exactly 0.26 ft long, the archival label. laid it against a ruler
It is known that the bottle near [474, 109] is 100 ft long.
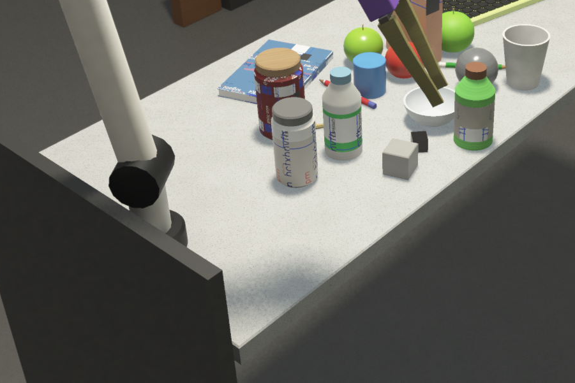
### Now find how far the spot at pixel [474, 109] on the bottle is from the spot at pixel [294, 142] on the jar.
0.9 ft

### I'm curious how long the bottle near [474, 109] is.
It looks closer to 0.4 ft, so I'd double-check that 100 ft.

